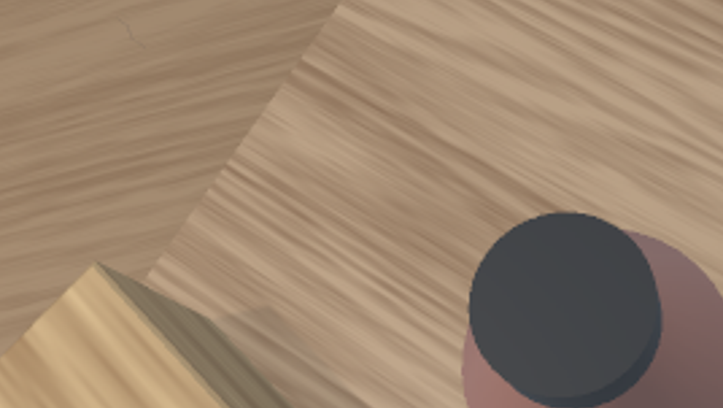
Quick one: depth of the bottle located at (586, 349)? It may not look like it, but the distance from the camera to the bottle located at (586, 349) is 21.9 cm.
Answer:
21.9 cm
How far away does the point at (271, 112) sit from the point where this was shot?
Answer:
approximately 51 cm
